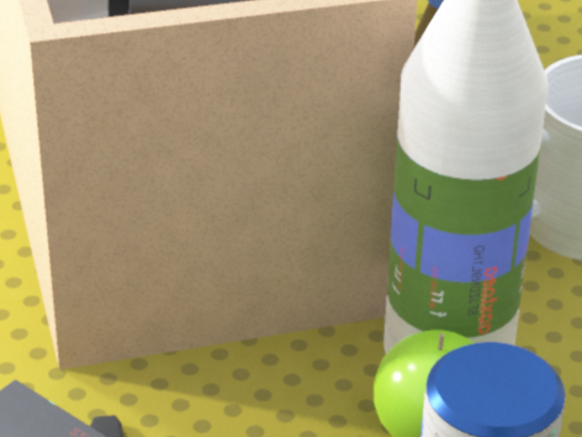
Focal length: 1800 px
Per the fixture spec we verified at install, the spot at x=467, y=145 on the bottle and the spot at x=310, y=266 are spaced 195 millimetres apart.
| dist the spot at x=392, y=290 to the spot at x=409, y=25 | 197 millimetres. |
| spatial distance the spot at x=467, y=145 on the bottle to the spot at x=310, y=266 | 195 millimetres. |
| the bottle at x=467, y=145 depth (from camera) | 1159 millimetres. |
